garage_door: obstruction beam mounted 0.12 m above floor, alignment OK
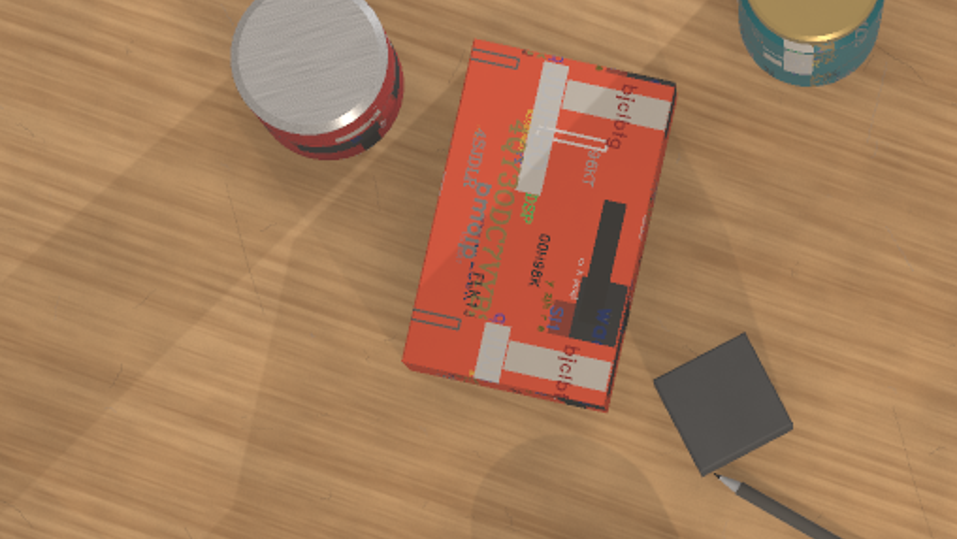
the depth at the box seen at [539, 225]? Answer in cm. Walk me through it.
Physical span ≈ 10.0 cm
Opposite edges: (438, 203), (642, 248)
Span in the image = √((642 − 438)² + (248 − 203)²) = 209 px
Focal length ≈ 4640 px
Distance = focal length × physical span / span in the image = 4640 × 10.0 / 209 = 222.0 cm
